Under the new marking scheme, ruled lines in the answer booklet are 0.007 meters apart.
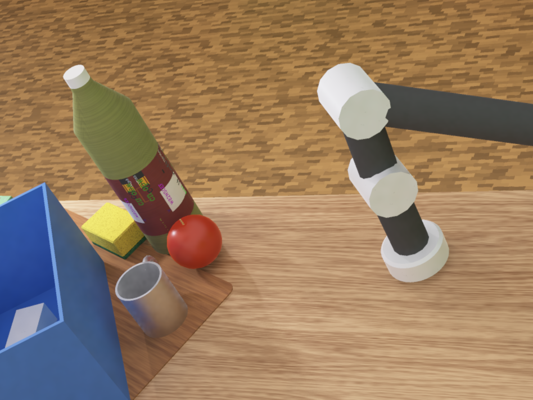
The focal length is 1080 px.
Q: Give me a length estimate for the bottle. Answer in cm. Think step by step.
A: Depth: about 148.1 cm
Opposite edges: (70, 68), (173, 223)
Span in pixels = sqrt((173 - 70)^2 + (223 - 68)^2) = 186 px
True span = depth * span in pixels / focal length = 148.1 * 186 / 1080 = 25.5 cm
